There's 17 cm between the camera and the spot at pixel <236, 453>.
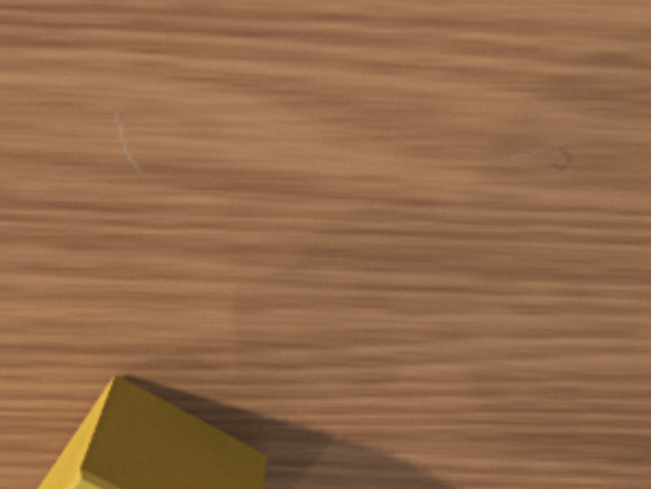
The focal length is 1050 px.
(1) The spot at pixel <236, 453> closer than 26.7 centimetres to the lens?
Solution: Yes.
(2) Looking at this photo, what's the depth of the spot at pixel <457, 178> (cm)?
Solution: 15.3
